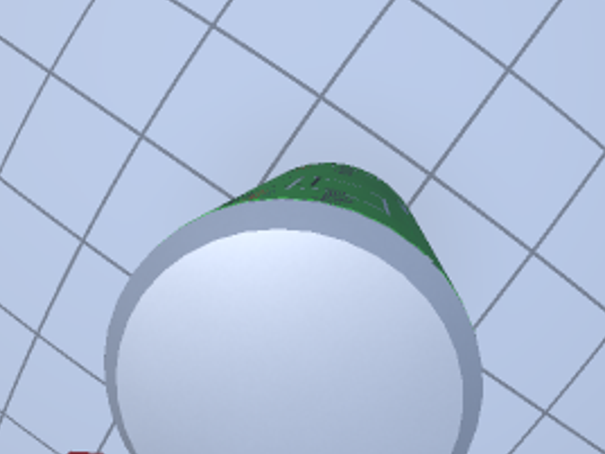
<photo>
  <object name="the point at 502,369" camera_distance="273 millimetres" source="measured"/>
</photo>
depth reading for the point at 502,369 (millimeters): 273
